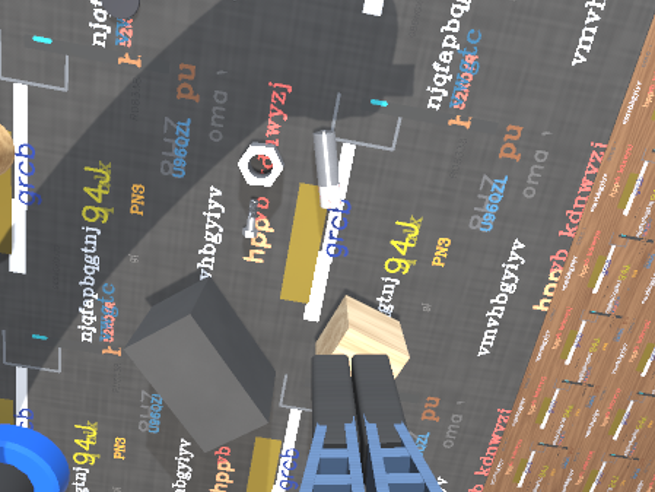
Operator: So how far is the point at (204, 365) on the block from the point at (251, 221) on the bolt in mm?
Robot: about 99 millimeters
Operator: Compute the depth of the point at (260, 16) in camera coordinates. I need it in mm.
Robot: about 297 millimeters
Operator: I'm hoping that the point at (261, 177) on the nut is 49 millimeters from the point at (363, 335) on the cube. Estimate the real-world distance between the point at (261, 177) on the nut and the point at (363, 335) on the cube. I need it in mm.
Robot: about 123 millimeters
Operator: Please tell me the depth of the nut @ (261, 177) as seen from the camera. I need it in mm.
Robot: about 324 millimeters
